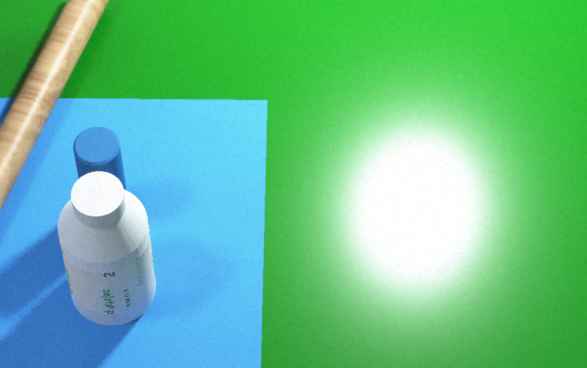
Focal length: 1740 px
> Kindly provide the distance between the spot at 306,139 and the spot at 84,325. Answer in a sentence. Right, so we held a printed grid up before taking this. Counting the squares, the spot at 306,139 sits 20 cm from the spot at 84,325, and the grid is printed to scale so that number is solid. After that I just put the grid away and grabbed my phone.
I get 20 cm.
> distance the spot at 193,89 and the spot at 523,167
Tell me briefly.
Straight line: 23.1 cm.
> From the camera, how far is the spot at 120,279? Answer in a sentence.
It's 105.6 cm away.
